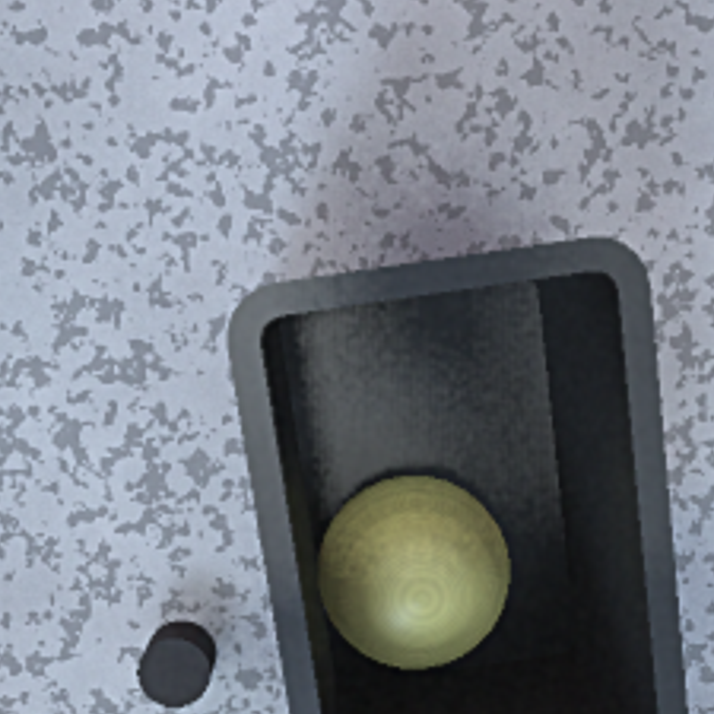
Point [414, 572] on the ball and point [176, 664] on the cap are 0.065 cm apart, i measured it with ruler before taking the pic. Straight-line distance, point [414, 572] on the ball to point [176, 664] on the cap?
Roughly 0.065 m. The 0.065 cm figure must have the wrong number or unit.
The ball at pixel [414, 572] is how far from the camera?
Approx. 0.188 m
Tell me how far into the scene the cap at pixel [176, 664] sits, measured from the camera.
Approx. 0.217 m
